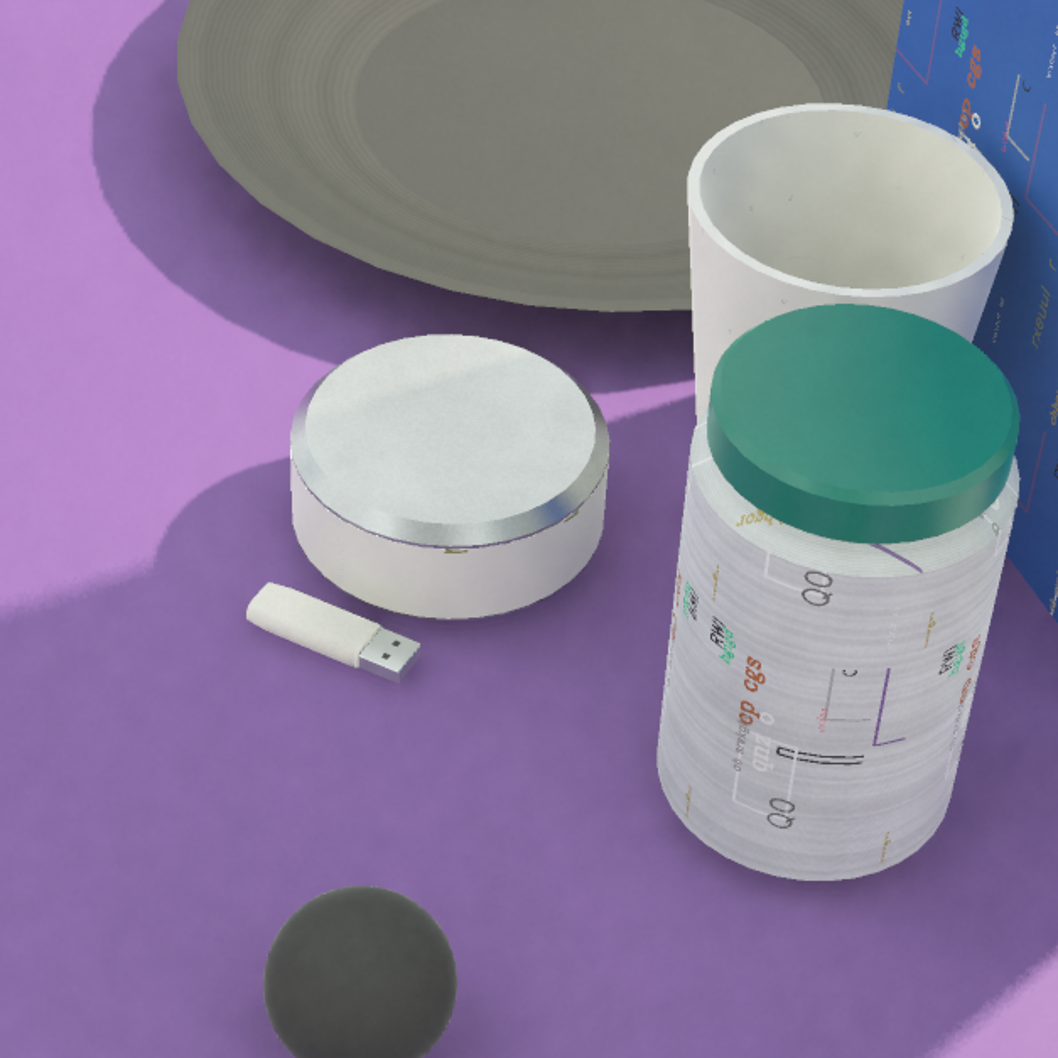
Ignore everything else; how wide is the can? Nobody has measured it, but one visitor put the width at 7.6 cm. 8.2 cm
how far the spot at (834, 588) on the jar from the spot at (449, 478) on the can 15.2 cm
